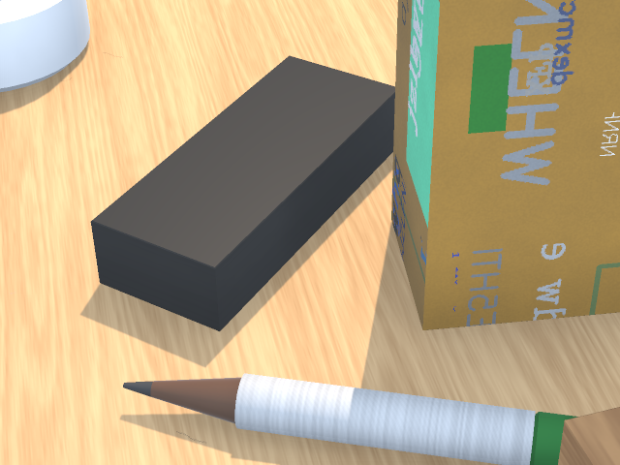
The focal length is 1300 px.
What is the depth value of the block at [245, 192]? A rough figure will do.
It's about 41 cm away.
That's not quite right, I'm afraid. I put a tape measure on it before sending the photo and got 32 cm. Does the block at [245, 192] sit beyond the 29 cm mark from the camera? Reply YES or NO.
YES
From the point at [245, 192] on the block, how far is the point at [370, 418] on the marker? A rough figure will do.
7 cm
